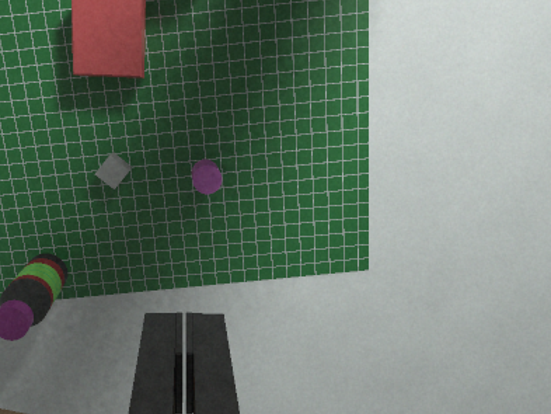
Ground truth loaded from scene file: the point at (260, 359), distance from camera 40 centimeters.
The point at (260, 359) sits 40 centimeters from the camera.
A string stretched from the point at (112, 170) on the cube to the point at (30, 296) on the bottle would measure 10.4 centimeters.
